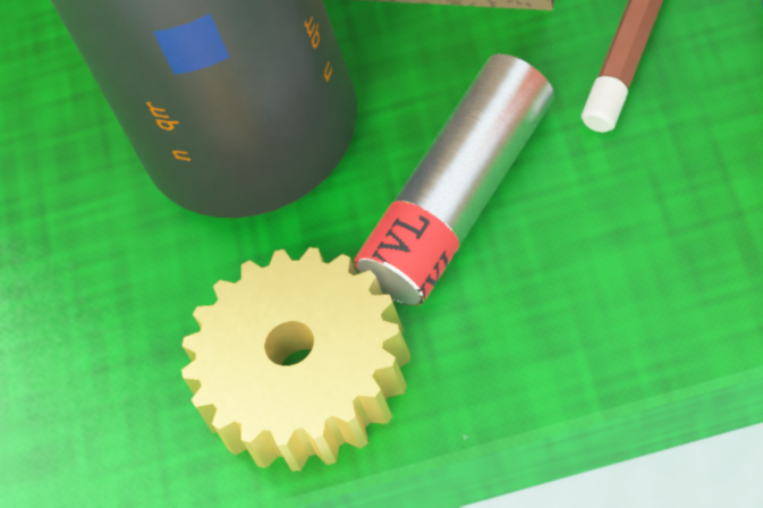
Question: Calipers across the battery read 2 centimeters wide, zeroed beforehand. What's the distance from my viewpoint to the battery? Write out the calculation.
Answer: True size = 2.0 cm (from the question)
Opposite edges: (422, 156), (488, 200)
Apparent size = sqrt((488 - 422)^2 + (200 - 156)^2) = 79 px
Focal length: about 1930 px
Distance = focal length * true size / apparent size = 1930 * 2.0 / 79 = 48.9 cm
